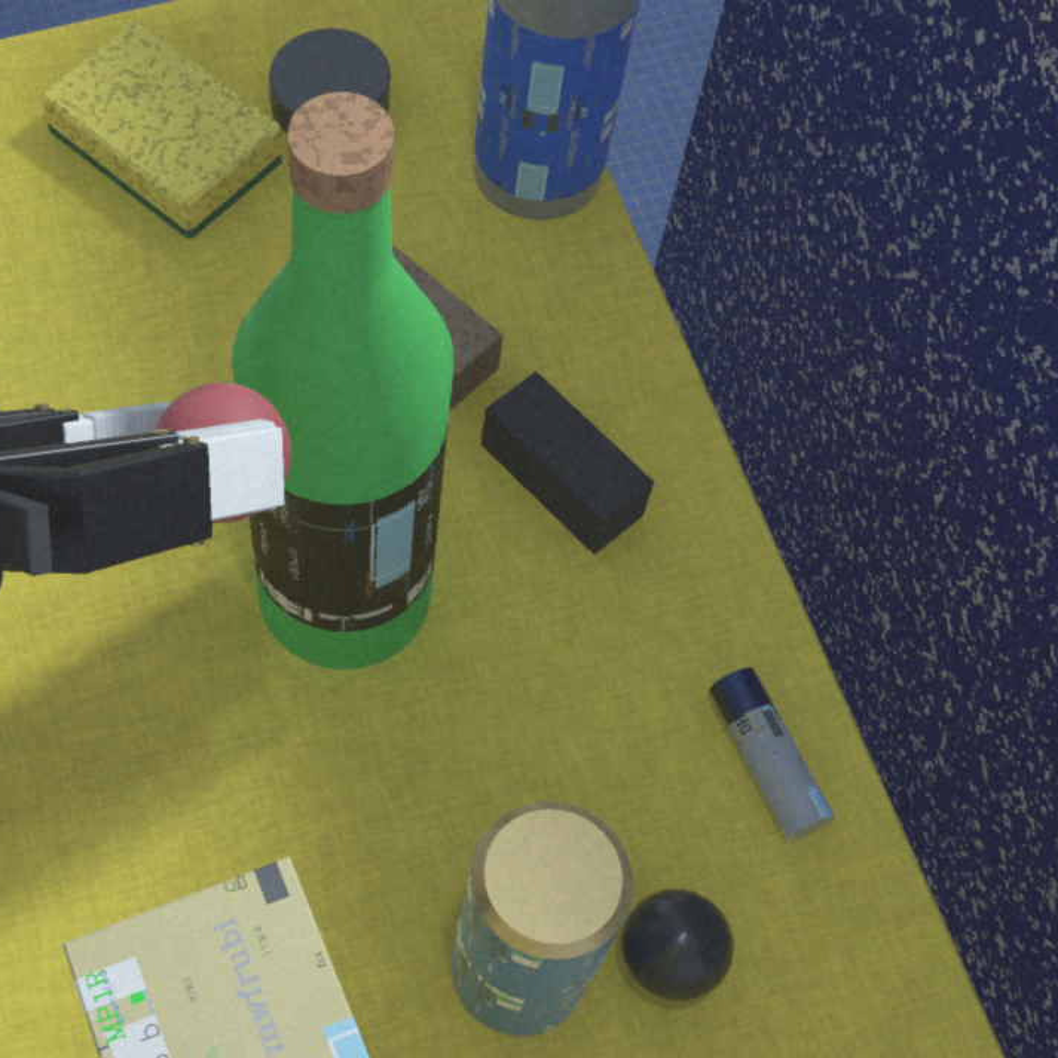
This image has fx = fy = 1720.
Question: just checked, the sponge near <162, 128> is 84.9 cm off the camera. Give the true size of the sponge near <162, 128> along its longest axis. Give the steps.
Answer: Depth = 84.9 cm (your figure)
Edge pixels: (80, 63), (245, 191)
Size in the image = √((245 − 80)² + (191 − 63)²) = 209 px
Physical size = depth × size in the image / focal length = 84.9 × 209 / 1720 = 10.3 cm
